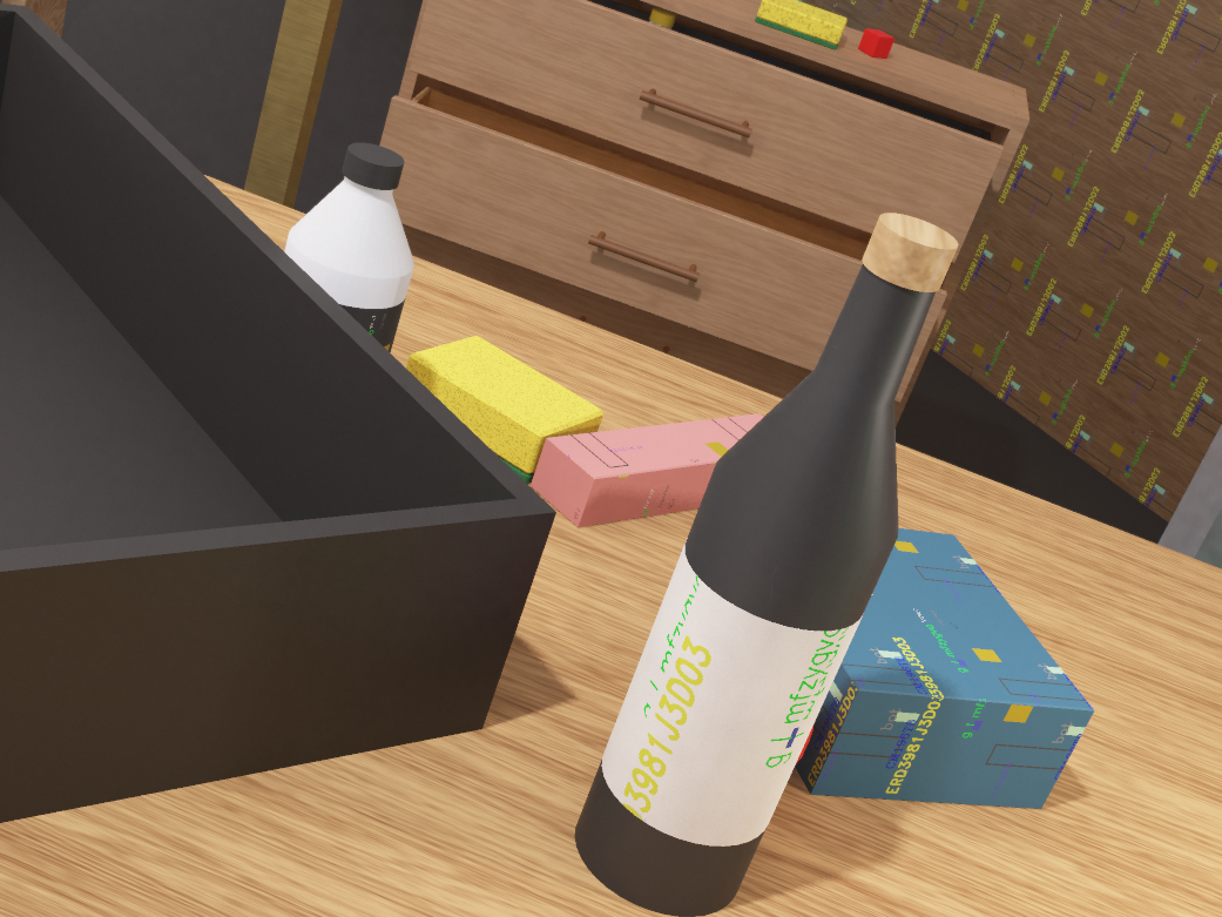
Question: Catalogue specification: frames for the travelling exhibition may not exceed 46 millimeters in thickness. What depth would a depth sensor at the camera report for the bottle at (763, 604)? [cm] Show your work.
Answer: Physical span ≈ 7.3 cm
Endpoints: (691, 528), (869, 597)
Span in pixels = sqrt((869 - 691)^2 + (597 - 528)^2) = 191 px
Focal length ≈ 1830 px
Distance = focal length * physical span / span in pixels = 1830 * 7.3 / 191 = 69.9 cm
